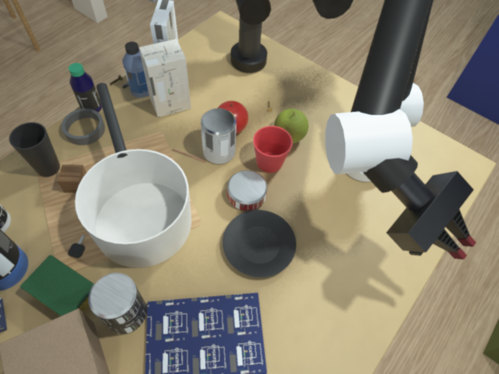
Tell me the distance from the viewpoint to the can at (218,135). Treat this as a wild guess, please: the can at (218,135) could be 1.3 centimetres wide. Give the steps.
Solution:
Actual size ≈ 7.1 cm
Edge pixels: (201, 136), (235, 136)
Size in the image = 235 - 201 = 34 px
Focal length ≈ 410 px
Distance = focal length × actual size / size in the image = 410 × 7.1 / 34 = 85.6 cm
